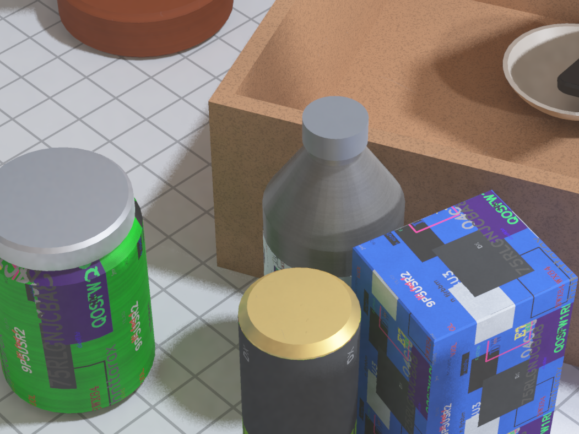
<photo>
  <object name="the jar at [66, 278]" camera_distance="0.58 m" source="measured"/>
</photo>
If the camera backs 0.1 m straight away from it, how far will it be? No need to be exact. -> 0.68 m
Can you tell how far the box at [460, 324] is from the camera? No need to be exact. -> About 0.53 m
